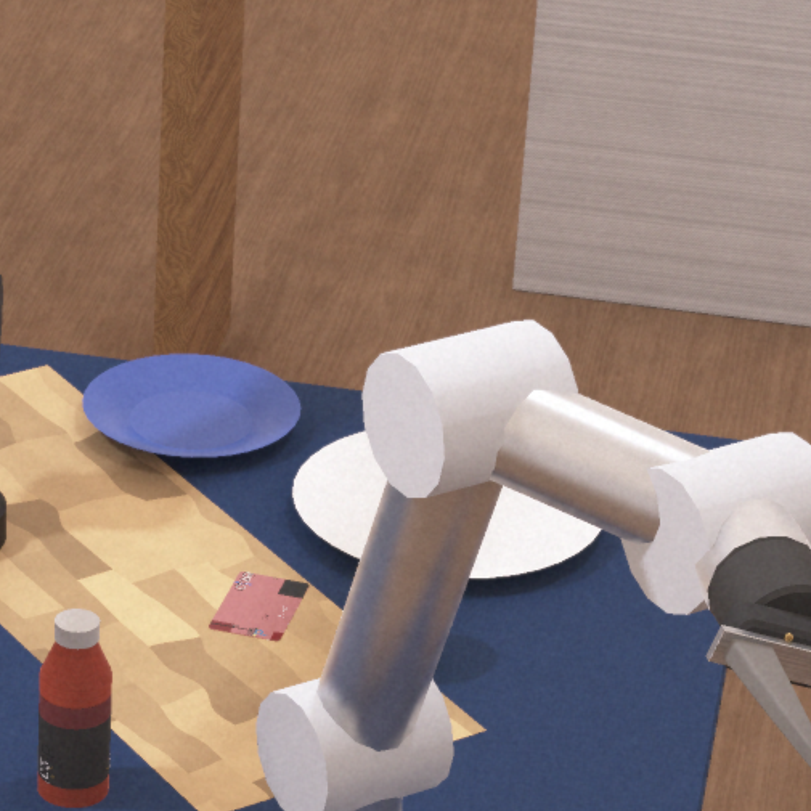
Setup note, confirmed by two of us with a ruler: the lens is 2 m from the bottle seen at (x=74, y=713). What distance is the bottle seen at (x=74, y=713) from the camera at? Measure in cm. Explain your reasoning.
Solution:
Depth ≈ 200.0 cm (from the question)
No estimate is needed, so the answer is 200.0 cm.
